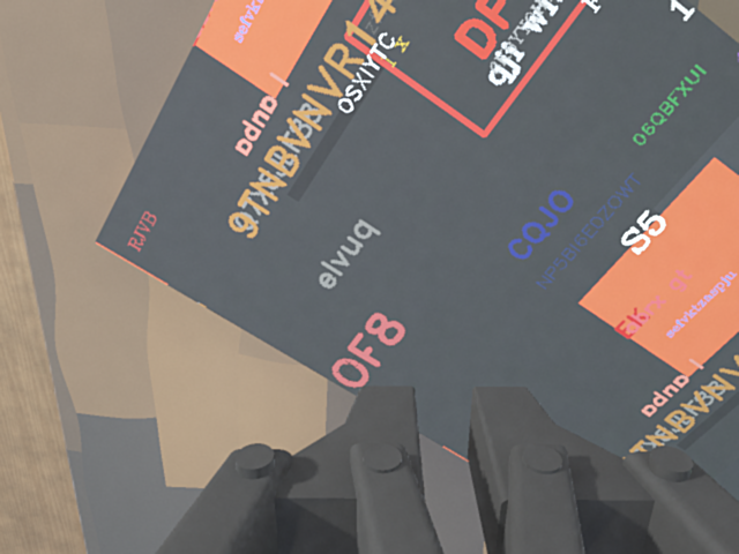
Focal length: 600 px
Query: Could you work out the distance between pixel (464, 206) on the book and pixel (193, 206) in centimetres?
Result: 8.2 cm.
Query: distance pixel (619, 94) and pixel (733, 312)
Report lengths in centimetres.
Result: 8 cm.
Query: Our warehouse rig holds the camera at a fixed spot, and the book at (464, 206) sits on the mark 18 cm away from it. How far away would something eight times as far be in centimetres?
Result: 144 cm.
